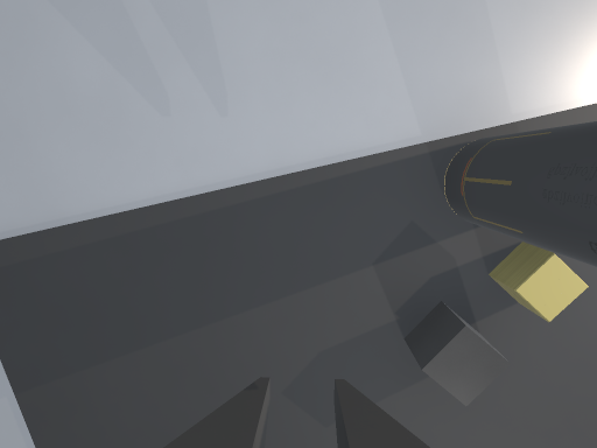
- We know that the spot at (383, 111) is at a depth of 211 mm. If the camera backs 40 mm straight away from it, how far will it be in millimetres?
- 251 mm.
